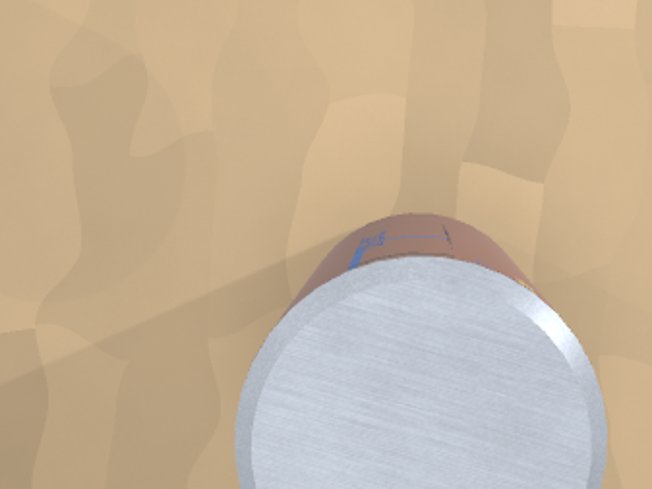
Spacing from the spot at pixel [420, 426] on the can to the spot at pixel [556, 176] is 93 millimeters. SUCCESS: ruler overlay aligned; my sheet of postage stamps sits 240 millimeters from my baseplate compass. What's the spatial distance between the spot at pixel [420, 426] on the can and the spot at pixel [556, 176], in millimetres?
The 3D distance between the spot at pixel [420, 426] on the can and the spot at pixel [556, 176] comes to 93 millimeters.

